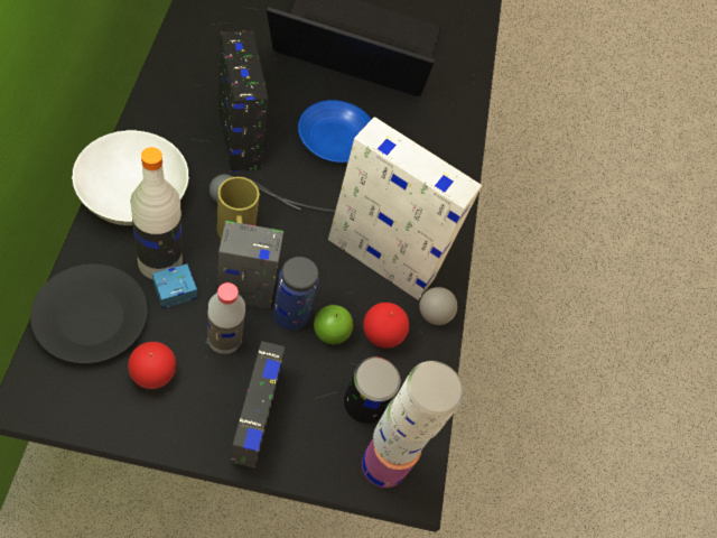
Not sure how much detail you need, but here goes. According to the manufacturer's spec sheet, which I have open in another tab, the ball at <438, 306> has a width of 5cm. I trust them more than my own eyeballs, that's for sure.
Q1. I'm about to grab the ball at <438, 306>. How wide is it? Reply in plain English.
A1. 5cm

